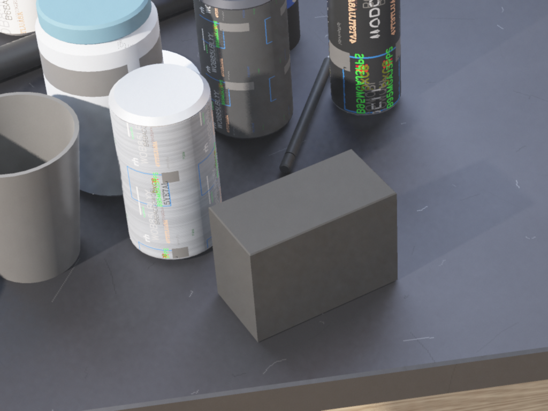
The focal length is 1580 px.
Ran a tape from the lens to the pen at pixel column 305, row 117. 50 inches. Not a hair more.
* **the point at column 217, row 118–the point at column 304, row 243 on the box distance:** 9.1 inches
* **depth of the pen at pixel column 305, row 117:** 50 inches
